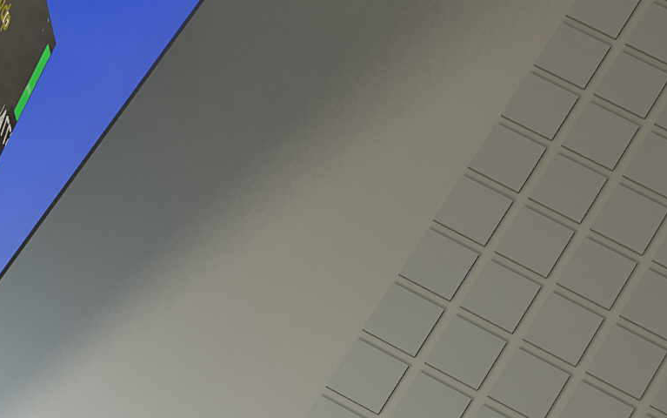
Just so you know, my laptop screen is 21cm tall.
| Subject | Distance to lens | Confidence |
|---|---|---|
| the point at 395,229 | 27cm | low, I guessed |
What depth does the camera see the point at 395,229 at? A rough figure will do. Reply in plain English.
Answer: The depth of the point at 395,229 is 69cm.
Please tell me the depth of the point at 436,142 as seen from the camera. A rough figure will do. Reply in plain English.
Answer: The camera is separated from the point at 436,142 by 70cm.
